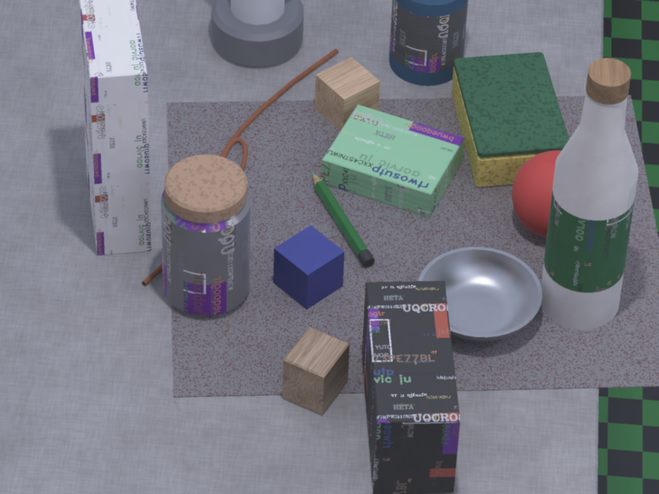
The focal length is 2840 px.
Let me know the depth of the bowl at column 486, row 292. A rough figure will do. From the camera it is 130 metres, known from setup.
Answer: I think there's been a mix-up: it looks like 2.1 metres, not 130 metres.
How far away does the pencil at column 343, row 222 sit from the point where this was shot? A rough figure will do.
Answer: 2.2 metres from the camera.
